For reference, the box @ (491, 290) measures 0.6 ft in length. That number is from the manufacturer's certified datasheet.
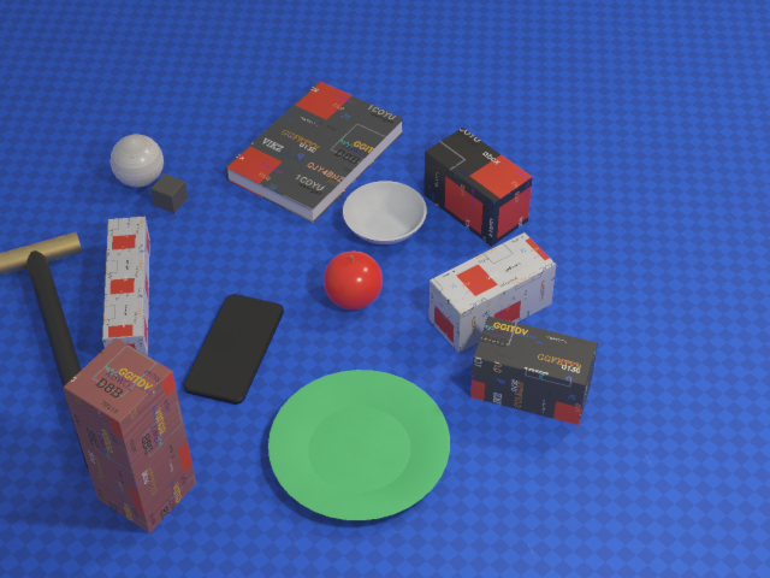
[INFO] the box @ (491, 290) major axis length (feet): 0.6
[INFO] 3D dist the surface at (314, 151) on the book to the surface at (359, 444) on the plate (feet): 1.8
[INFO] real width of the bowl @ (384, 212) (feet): 0.4
